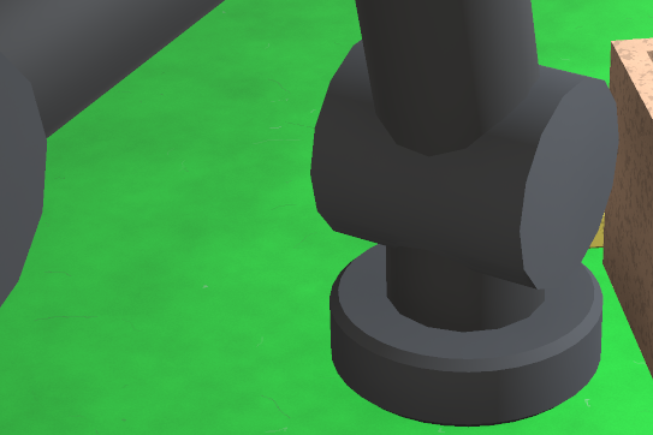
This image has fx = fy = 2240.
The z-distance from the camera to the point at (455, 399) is 96.1 cm.
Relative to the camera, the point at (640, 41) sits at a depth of 102.9 cm.
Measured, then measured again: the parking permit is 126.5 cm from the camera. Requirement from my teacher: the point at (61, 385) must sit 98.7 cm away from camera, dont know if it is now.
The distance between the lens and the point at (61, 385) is 101.1 cm.
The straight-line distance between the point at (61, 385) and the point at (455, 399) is 18 cm.
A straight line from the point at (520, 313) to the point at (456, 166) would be 9 cm long.
